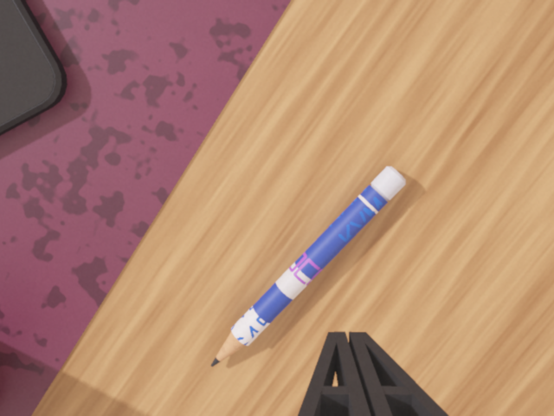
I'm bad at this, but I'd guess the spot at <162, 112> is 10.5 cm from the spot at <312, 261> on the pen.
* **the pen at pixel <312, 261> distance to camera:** 19.3 cm
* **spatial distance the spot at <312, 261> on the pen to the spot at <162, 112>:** 7.7 cm
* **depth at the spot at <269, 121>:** 19.3 cm
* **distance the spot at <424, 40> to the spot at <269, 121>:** 6.3 cm
